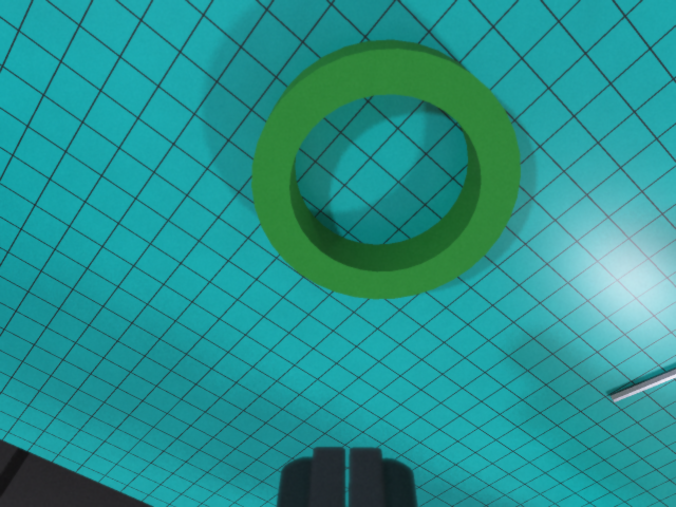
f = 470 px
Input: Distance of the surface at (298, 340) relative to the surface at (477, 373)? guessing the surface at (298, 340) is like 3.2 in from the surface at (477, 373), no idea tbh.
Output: Just about 4.1 in.
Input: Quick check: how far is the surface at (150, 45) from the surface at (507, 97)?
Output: Around 5.6 in, point to point.
